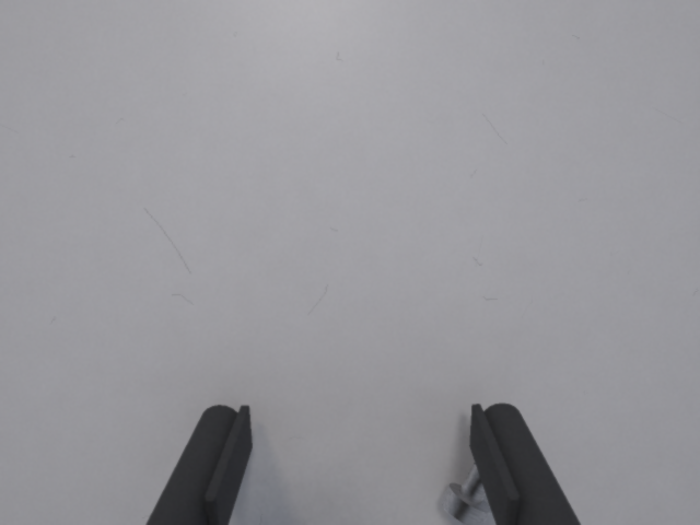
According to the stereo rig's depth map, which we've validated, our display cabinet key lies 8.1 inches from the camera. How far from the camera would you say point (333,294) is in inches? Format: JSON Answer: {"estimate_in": 5.1}
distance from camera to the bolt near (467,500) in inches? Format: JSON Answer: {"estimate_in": 5}
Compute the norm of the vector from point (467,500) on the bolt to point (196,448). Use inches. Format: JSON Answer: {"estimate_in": 2.6}
